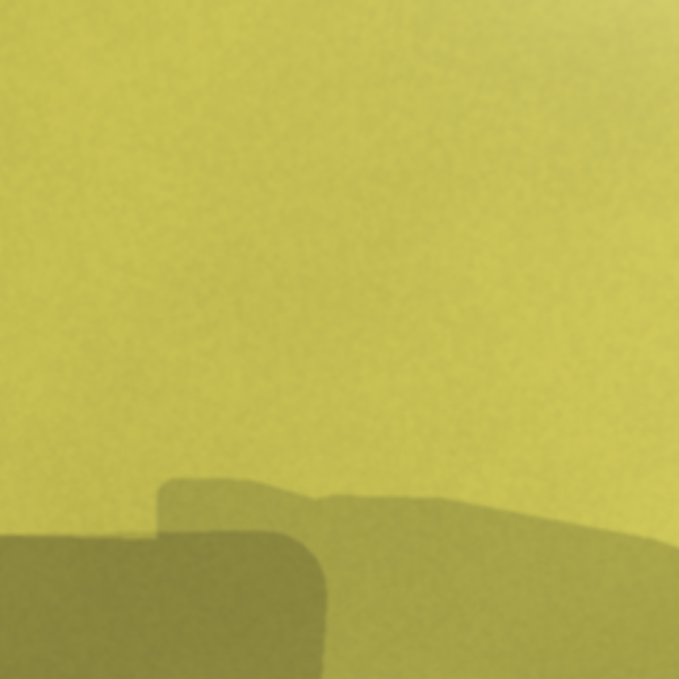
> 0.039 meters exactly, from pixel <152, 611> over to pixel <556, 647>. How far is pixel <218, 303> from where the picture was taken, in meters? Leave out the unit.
0.11
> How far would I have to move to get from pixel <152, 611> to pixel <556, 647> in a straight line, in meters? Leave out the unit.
0.039
